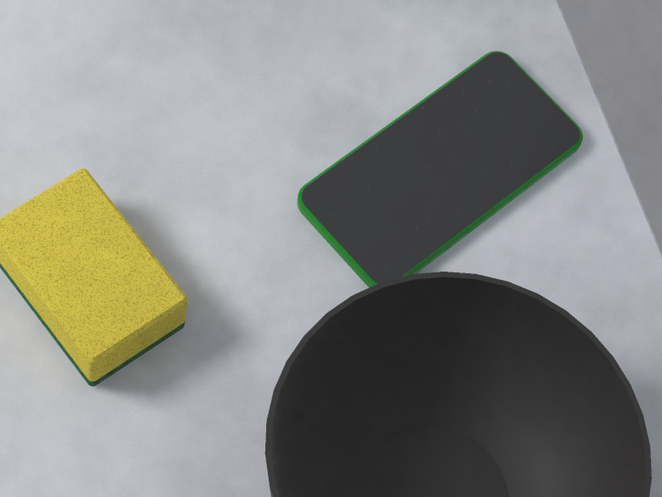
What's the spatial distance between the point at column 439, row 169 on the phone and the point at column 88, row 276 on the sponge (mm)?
210 mm

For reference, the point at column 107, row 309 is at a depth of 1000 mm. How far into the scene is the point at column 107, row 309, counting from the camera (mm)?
1000 mm

